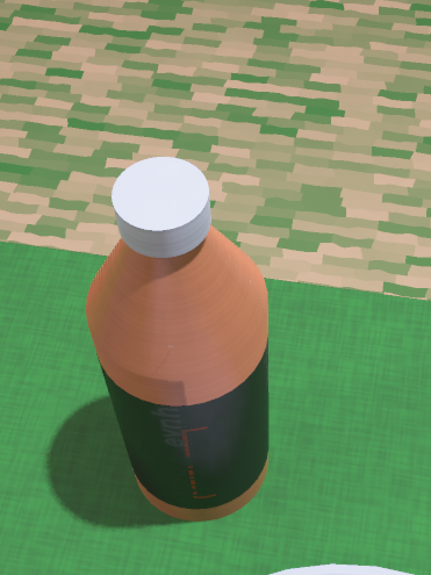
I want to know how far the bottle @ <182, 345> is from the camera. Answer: 305 mm
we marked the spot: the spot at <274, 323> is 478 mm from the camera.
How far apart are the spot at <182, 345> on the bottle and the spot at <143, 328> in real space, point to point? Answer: 14 mm
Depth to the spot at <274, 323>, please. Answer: 478 mm
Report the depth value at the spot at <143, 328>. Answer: 303 mm
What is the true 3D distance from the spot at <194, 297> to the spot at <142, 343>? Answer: 25 mm
